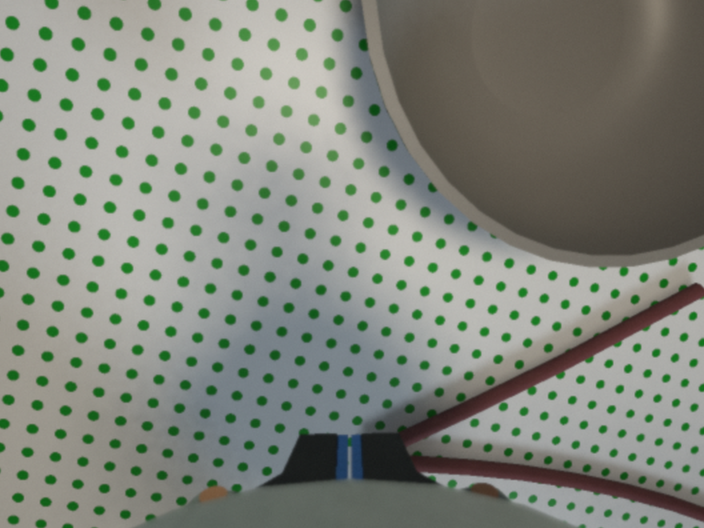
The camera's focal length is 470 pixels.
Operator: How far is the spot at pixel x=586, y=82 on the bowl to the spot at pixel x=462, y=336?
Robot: 9 cm or so.
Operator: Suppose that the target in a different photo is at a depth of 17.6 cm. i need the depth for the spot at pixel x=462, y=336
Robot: It's roughly 16.4 cm from the lens.
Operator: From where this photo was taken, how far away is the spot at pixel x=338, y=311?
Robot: About 15.6 cm.
